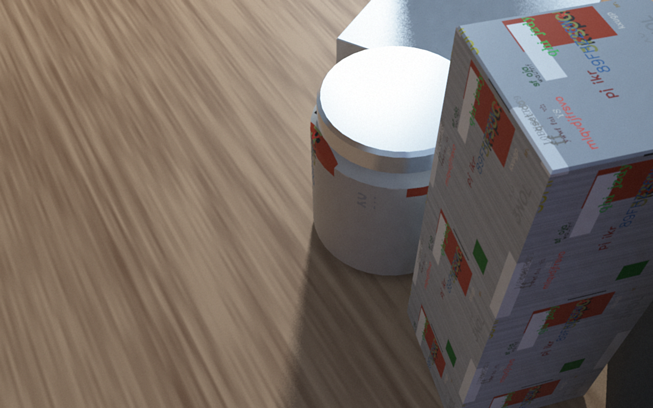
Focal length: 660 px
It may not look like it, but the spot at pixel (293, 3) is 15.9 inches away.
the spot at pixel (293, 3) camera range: 15.9 inches.
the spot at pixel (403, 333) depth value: 10.3 inches.
